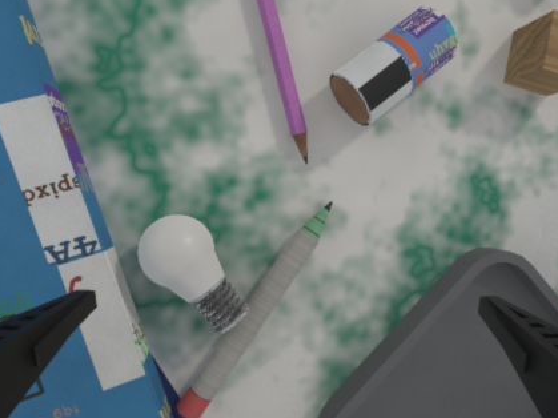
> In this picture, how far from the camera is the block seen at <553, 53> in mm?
177
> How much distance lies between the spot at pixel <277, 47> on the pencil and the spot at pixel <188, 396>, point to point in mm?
146
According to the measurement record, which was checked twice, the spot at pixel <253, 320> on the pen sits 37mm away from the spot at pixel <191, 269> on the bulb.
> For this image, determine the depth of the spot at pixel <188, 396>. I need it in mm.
176
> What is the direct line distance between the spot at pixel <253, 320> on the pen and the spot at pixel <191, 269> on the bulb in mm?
37
